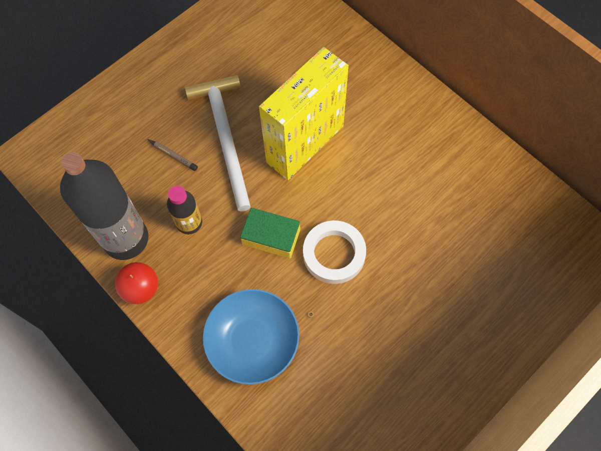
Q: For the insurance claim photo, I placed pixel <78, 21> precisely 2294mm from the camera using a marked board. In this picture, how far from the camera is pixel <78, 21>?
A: 2294mm, as you mentioned.
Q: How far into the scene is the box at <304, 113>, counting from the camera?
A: 1065mm from the camera.
